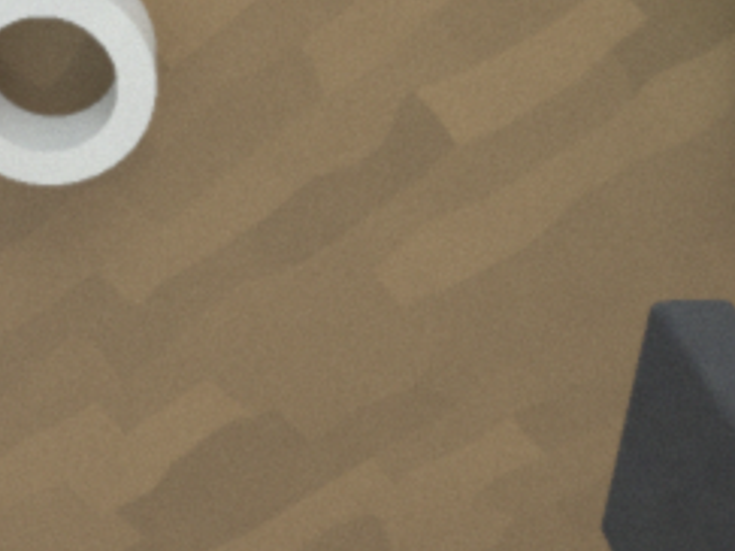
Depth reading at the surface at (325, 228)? 328 millimeters from the camera.
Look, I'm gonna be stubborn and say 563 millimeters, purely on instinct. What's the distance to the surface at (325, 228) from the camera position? Its depth is about 328 millimeters.
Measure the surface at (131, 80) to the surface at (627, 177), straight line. About 124 millimeters apart.
